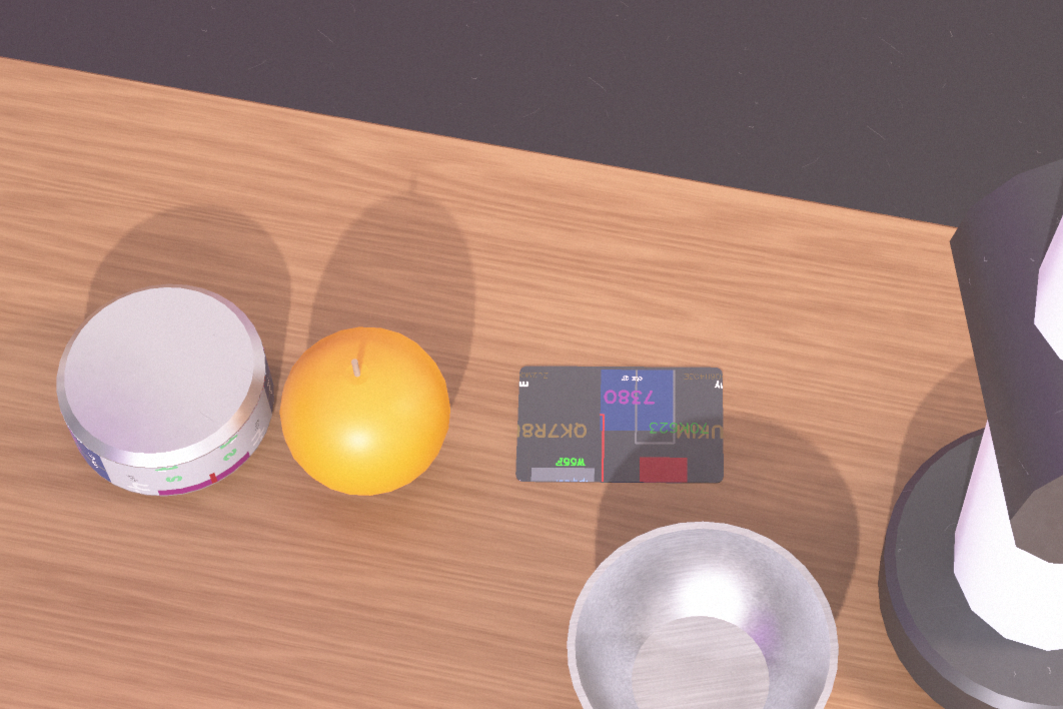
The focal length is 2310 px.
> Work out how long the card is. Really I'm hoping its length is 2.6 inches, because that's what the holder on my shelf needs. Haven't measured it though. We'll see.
around 3.4 inches
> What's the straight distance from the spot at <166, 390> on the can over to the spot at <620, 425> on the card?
around 7.3 inches
